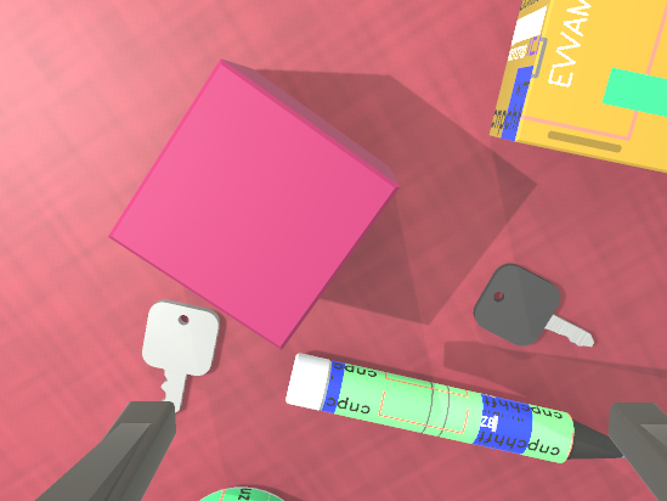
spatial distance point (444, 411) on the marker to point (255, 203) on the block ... 0.11 meters
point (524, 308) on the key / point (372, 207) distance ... 0.09 meters
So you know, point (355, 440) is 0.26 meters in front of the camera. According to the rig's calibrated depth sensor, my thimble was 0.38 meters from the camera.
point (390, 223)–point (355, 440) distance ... 0.09 meters
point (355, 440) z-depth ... 0.26 meters
